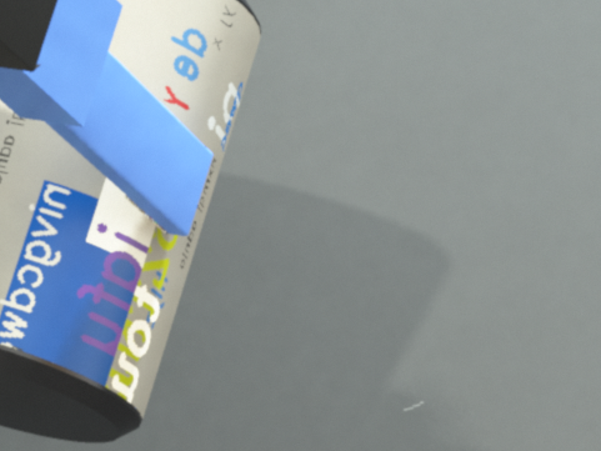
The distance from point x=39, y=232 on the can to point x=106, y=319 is 2.5 centimetres.
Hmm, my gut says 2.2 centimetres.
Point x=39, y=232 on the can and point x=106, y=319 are 2.5 centimetres apart.
